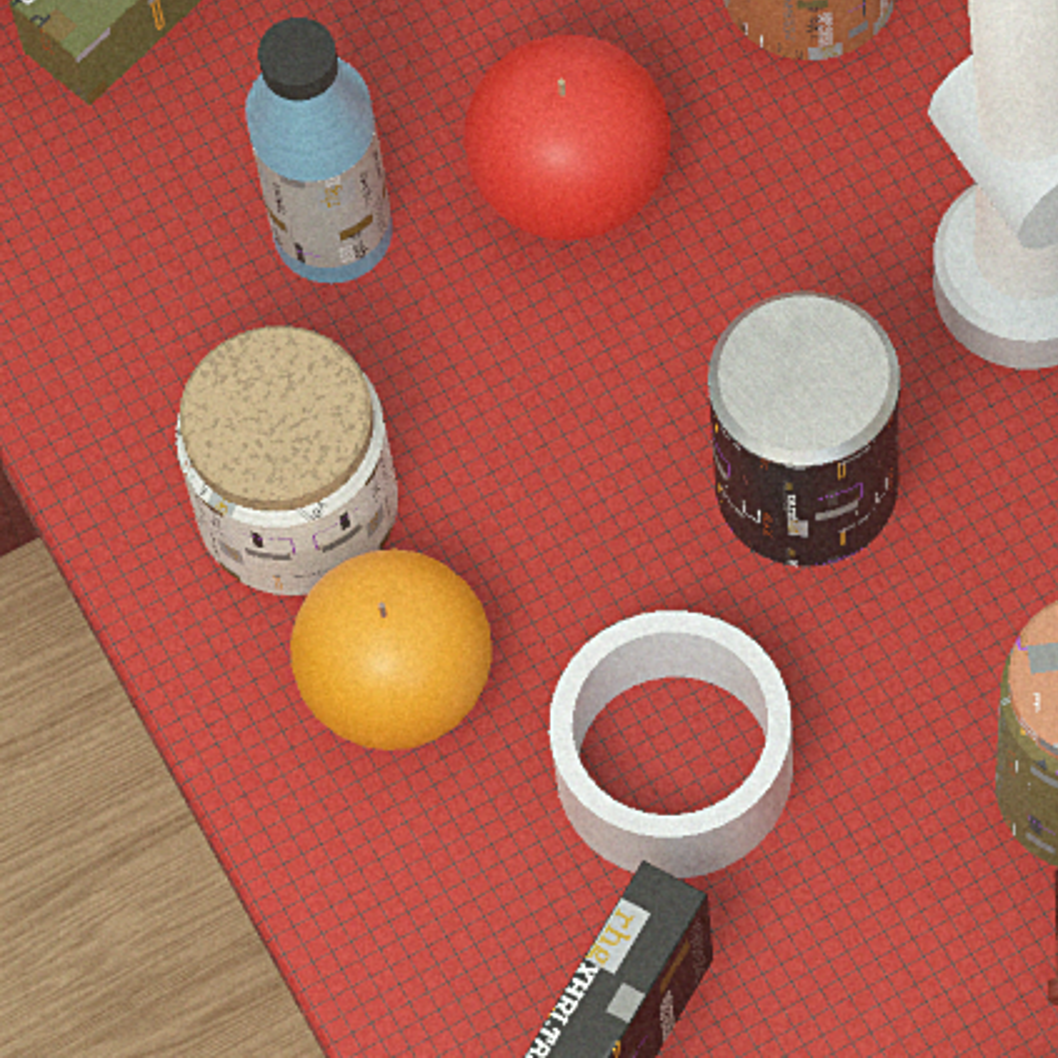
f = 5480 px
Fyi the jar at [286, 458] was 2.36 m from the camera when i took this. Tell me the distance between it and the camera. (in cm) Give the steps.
Depth = 236.0 cm, as given
Answer: 236.0 cm
